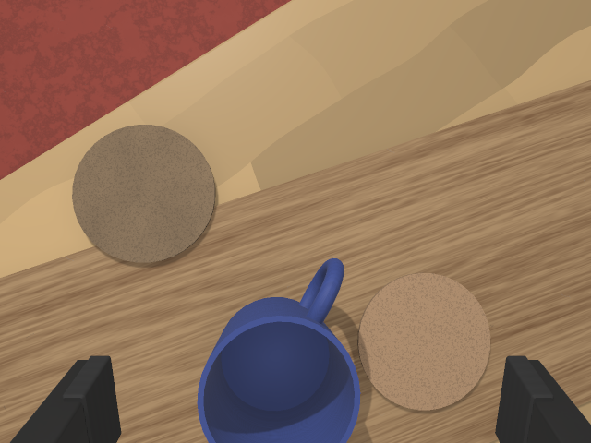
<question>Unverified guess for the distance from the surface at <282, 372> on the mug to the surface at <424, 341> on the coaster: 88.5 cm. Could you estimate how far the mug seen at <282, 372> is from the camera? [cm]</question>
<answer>35.4 cm from the camera.</answer>
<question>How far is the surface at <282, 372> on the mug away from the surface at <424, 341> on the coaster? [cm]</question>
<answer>Roughly 10.4 cm.</answer>
